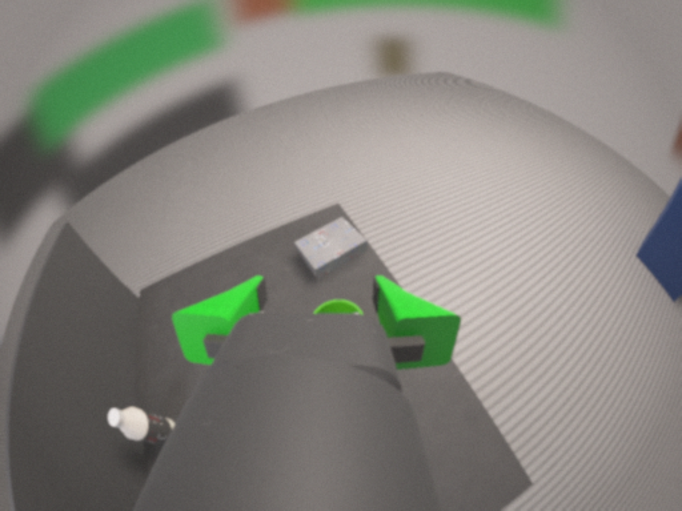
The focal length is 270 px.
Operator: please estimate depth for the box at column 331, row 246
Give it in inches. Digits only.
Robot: 22.1
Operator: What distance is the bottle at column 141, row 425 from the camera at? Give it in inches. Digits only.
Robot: 11
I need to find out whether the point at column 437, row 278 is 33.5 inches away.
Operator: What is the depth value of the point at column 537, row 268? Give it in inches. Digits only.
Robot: 48.4
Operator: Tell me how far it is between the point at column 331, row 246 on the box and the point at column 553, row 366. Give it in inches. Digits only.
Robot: 46.5
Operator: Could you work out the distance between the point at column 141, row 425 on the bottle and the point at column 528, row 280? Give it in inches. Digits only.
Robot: 64.2
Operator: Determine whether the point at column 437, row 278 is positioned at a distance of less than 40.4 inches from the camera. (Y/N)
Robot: N
